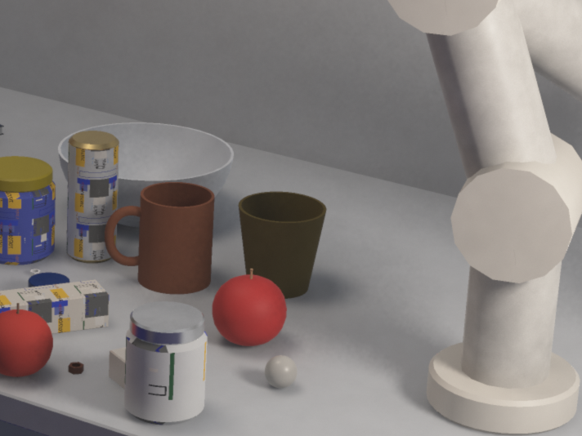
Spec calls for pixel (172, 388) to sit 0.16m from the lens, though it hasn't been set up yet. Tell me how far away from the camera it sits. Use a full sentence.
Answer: The range from the camera to pixel (172, 388) is 1.82m.
